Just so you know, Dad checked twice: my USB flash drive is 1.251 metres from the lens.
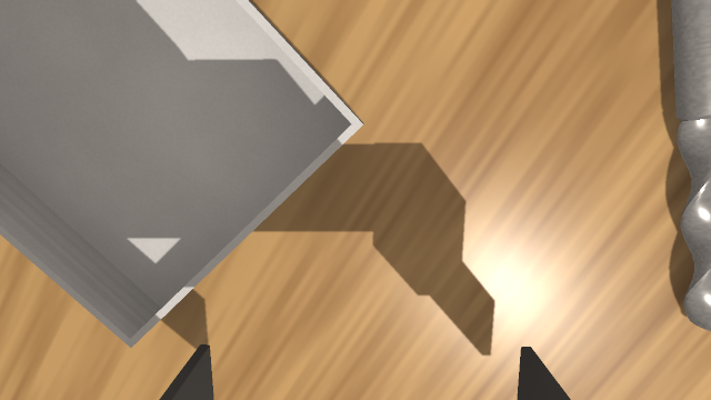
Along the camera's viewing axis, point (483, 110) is 0.12 metres out.
